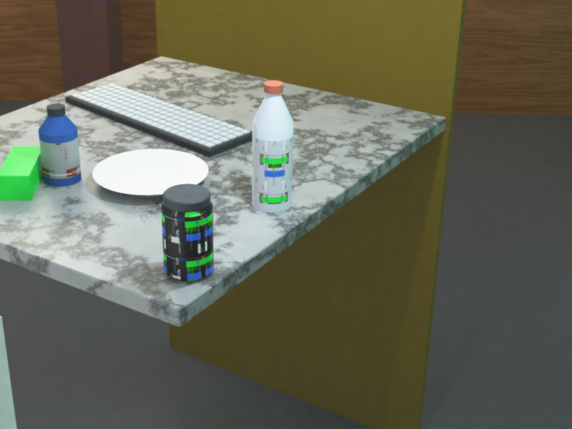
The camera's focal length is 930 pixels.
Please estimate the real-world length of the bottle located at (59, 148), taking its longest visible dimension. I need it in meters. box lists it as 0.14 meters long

0.14 meters

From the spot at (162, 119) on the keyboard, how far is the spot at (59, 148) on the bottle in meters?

0.33 meters

